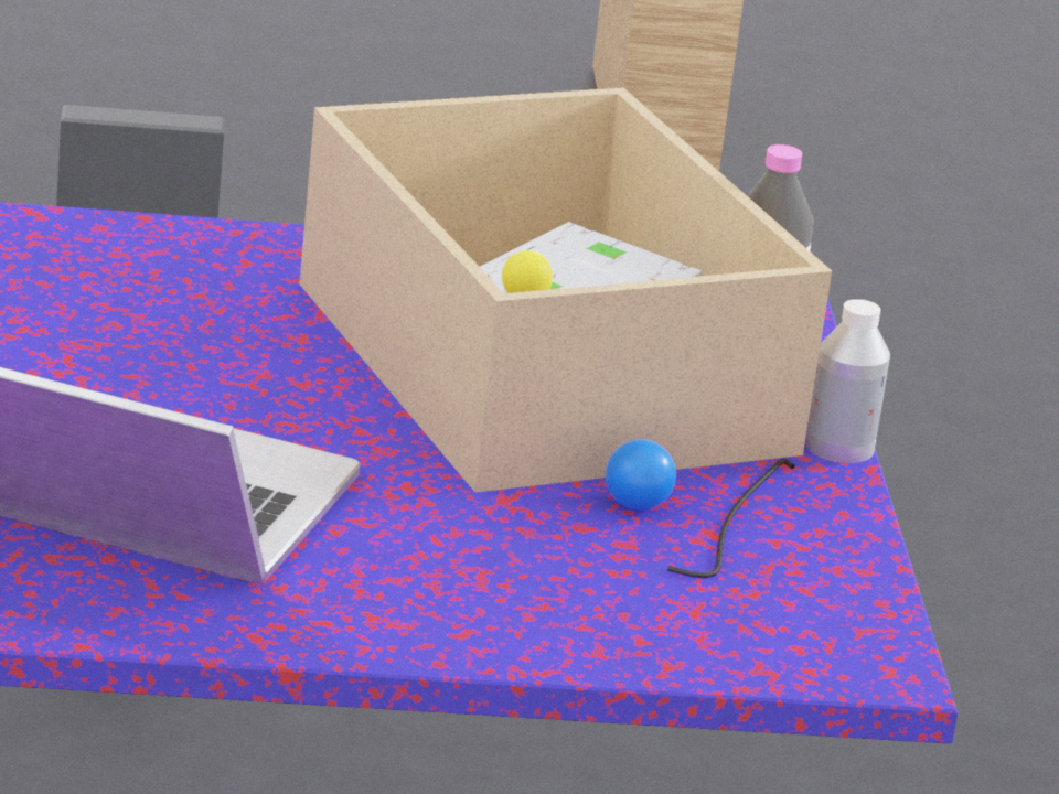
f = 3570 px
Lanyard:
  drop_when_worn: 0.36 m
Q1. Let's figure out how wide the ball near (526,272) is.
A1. 0.04 m.

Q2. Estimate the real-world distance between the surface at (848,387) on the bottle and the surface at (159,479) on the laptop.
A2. 0.64 m.

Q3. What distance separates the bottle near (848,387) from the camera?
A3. 2.96 m.

